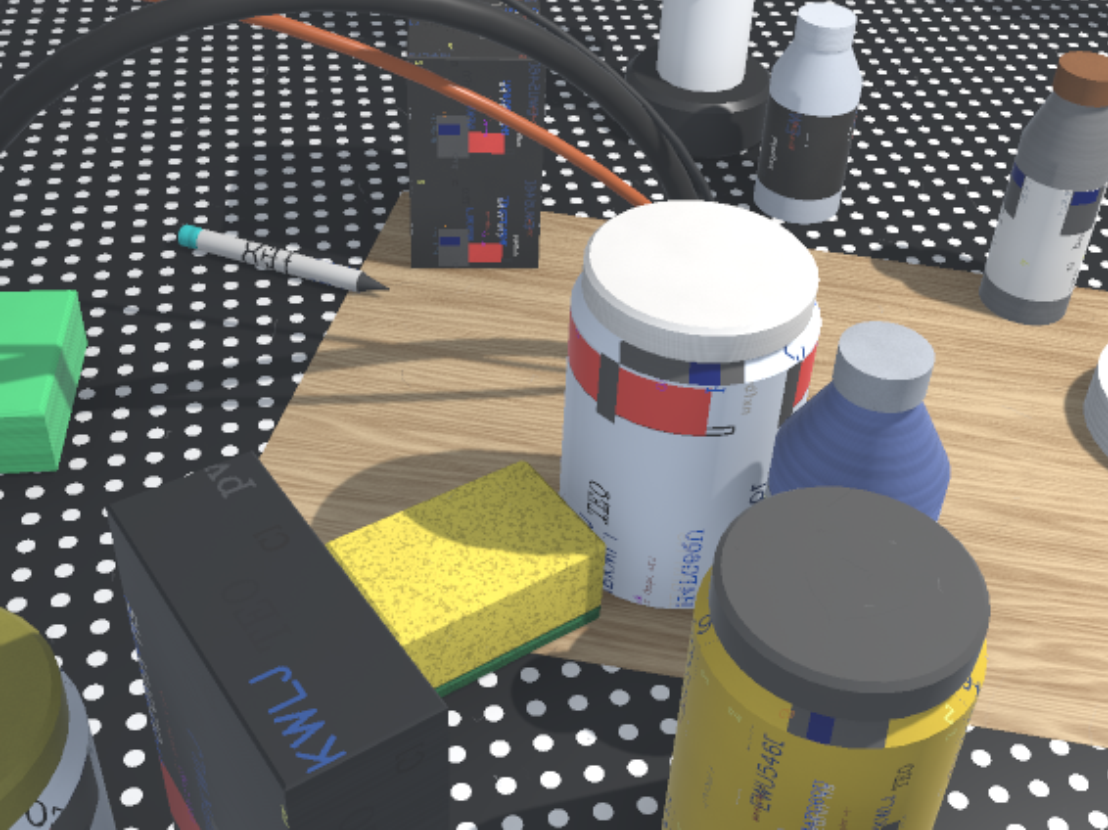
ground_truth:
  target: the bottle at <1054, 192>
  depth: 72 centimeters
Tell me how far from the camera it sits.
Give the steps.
Depth = 72.0 cm (given)
There's nothing to calculate: the depth is 72.0 cm.
